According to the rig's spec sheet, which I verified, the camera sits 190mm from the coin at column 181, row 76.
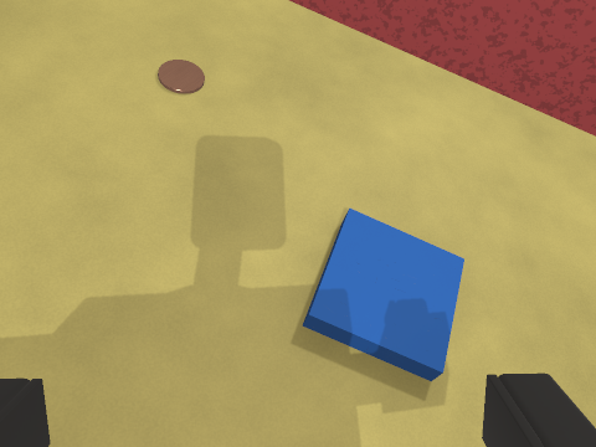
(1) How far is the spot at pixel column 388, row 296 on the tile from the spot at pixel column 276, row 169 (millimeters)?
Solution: Around 57mm
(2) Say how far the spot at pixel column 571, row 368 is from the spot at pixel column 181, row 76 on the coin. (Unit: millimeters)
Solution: Around 160mm
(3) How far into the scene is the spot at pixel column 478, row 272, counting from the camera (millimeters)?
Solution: Around 175mm
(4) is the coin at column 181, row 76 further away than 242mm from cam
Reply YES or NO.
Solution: NO
